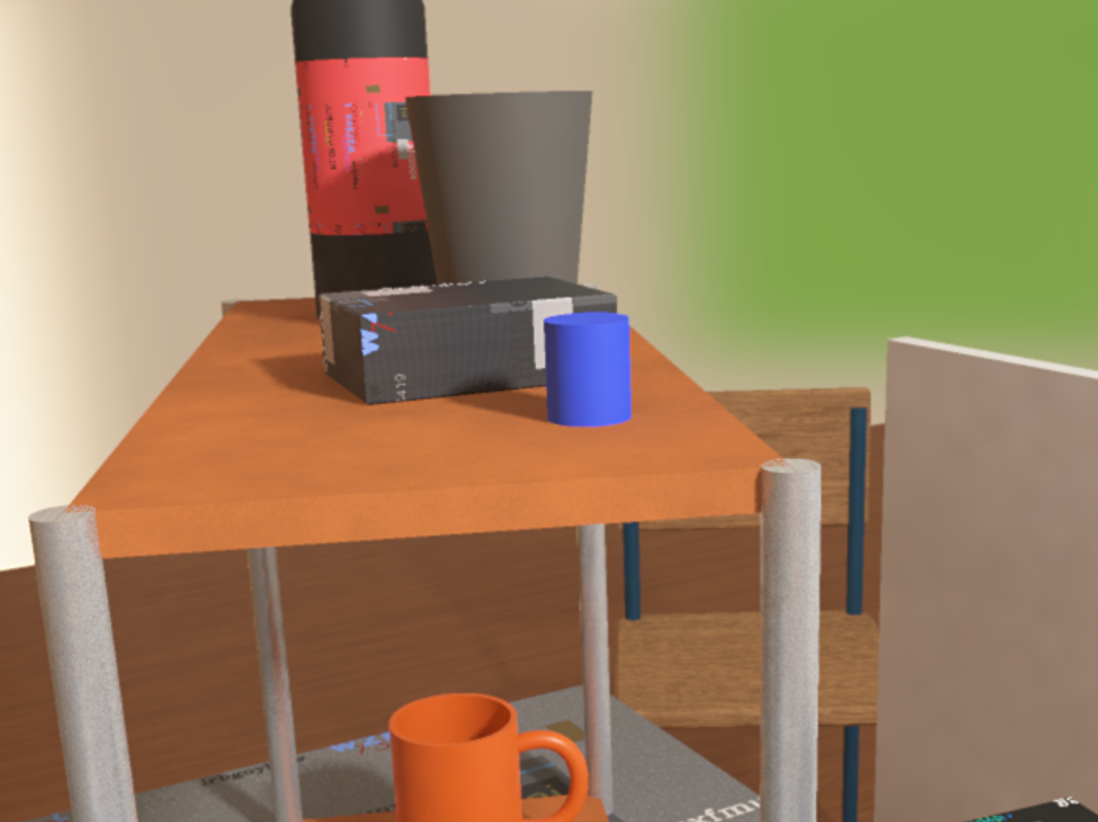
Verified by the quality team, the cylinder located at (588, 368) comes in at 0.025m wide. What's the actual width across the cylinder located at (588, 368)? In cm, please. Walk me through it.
True size ≈ 2.5 cm (as stated)
So the width is 2.5 cm.
